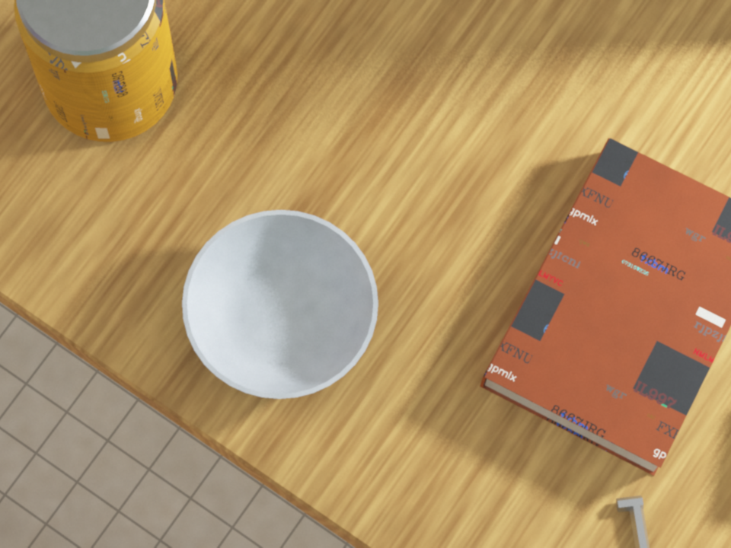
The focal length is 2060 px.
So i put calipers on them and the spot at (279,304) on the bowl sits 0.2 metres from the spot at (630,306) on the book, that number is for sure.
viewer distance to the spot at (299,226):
1.2 metres.
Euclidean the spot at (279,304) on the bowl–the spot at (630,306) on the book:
0.2 metres.
